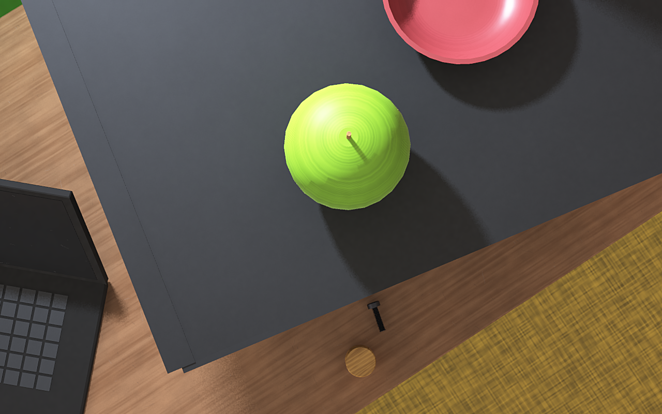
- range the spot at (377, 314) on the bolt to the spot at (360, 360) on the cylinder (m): 0.058
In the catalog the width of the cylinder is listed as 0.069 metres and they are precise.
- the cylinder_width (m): 0.069
